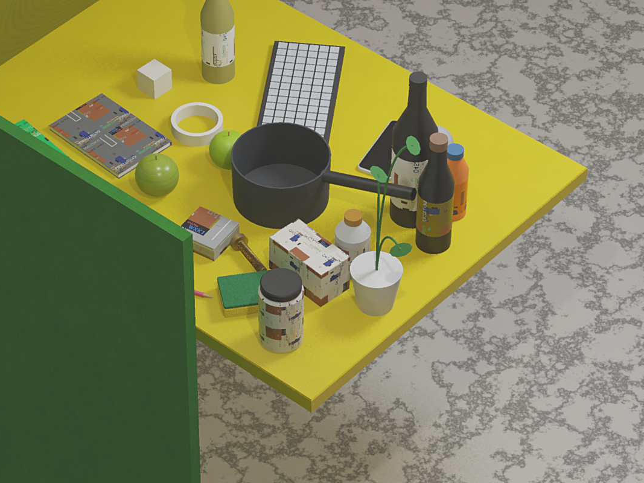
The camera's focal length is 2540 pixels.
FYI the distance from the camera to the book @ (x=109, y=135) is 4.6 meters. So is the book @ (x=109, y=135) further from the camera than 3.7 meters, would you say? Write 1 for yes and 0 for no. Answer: 1
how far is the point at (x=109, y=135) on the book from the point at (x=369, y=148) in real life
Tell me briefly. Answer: 0.5 meters
